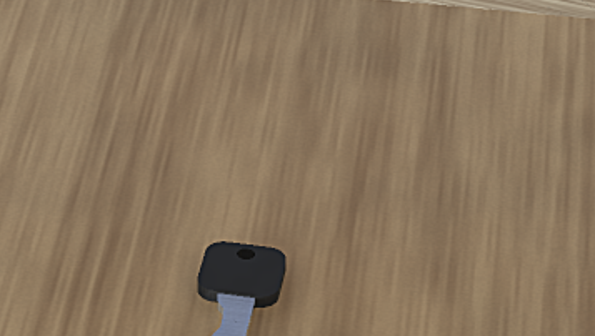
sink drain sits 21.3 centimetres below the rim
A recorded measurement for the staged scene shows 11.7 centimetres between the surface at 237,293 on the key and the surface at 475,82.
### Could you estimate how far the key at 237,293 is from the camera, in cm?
~65.6 centimetres.

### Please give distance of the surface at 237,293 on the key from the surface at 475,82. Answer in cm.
11.7 centimetres.

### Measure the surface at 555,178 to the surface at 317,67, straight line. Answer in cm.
~7.6 centimetres.

